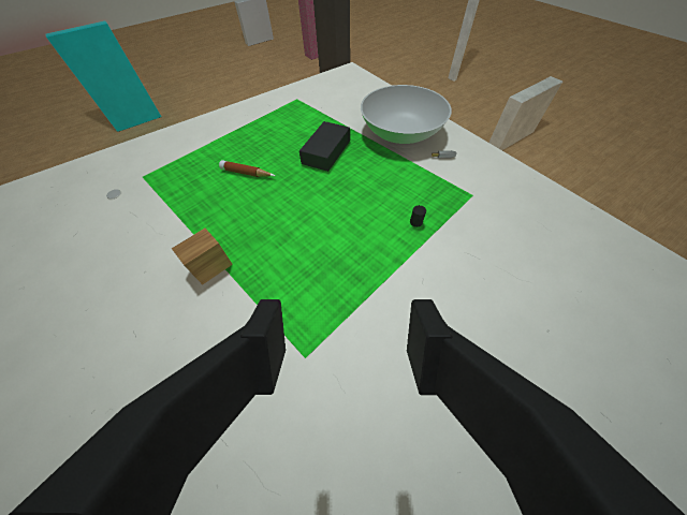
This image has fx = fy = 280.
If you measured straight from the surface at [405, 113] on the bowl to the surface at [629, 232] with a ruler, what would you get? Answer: Just about 39.2 cm.
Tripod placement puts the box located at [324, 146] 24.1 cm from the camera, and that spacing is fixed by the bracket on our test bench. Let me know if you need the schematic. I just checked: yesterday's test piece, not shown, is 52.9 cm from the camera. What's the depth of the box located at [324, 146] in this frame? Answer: 24.1 cm.
